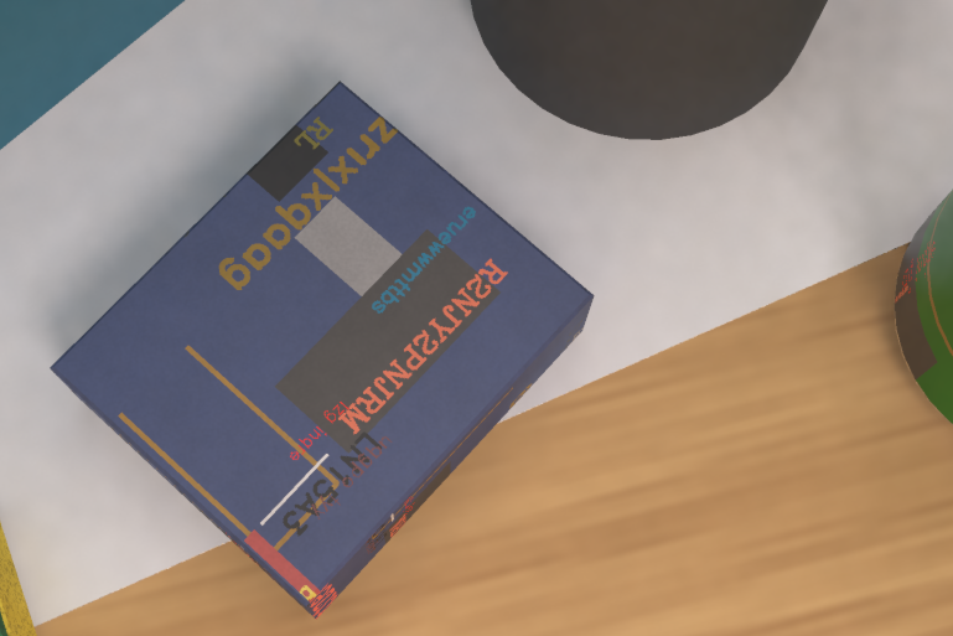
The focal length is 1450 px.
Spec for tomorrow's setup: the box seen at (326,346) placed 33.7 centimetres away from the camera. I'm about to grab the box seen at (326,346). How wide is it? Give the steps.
Distance from the camera ≈ 29.0 cm
Endpoints: (182, 493), (466, 188)
Size in the image = √((466 − 182)² + (493 − 188)²) = 417 px
Real size = distance from the camera × size in the image / focal length = 29.0 × 417 / 1450 = 8.3 cm
